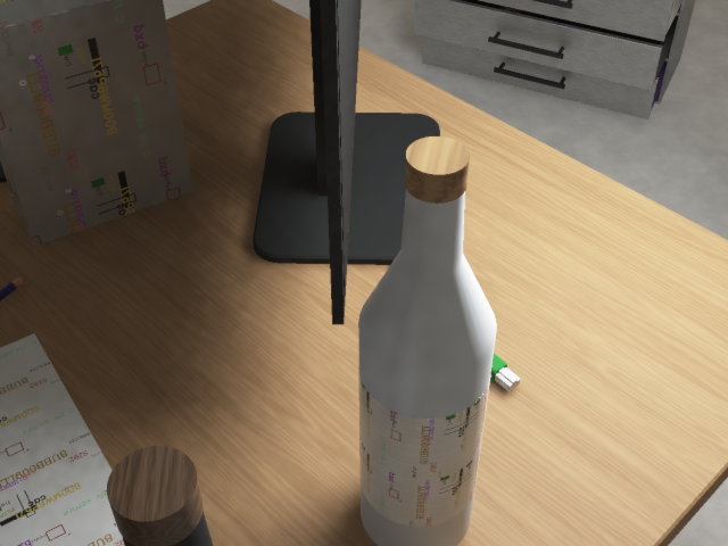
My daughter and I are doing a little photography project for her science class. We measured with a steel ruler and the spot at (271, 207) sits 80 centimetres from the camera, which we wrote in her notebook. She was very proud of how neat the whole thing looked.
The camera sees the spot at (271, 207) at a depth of 80 centimetres.
